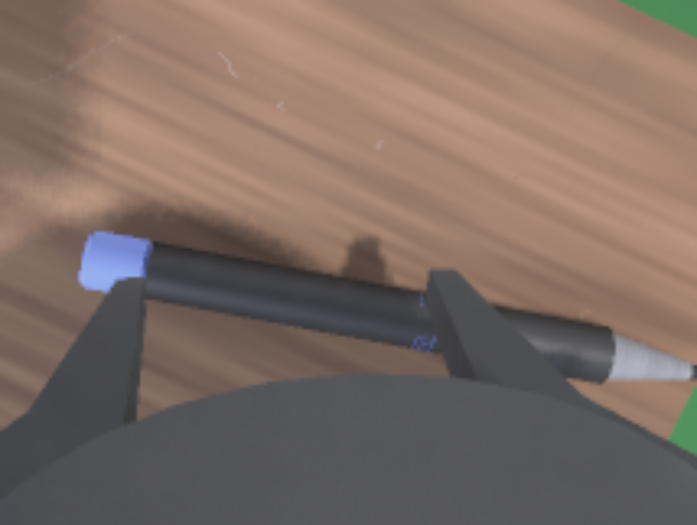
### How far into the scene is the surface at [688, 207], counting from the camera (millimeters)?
About 212 mm

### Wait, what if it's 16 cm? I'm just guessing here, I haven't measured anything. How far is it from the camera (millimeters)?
About 212 mm

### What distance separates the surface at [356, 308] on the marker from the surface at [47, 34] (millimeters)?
About 83 mm

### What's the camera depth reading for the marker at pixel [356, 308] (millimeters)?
About 197 mm

